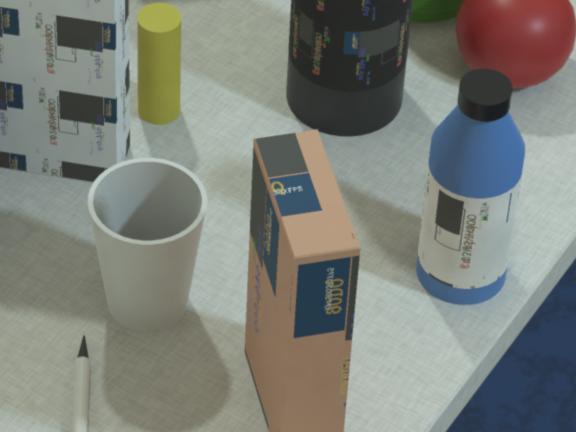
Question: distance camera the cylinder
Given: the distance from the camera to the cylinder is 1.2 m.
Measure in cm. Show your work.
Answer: Distance from the camera = 120.0 cm (given)
Answer: 120.0 cm
